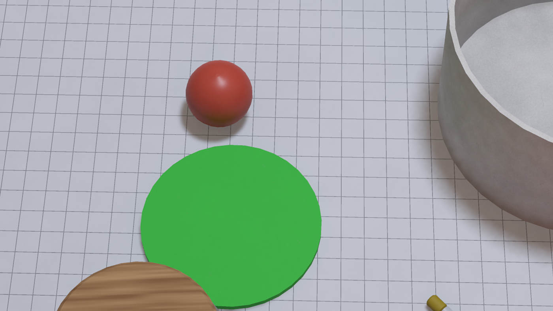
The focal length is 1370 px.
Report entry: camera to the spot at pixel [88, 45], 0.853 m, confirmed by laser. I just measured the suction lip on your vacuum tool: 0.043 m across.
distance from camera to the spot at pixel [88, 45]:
0.853 m
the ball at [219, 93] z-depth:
0.791 m
